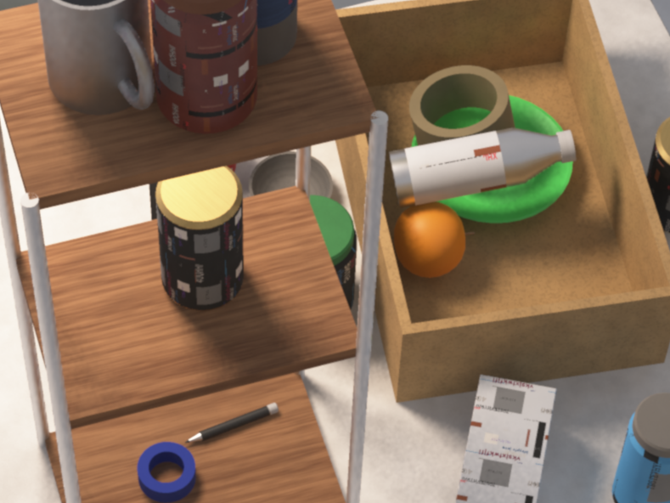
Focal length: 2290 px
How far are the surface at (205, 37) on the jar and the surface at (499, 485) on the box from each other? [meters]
0.69 m
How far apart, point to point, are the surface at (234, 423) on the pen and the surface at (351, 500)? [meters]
0.15 m
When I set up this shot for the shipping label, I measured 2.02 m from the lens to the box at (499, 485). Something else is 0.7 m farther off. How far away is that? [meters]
2.72 m
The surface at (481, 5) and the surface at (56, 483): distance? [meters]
0.64 m
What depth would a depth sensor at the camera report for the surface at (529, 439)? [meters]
2.05 m
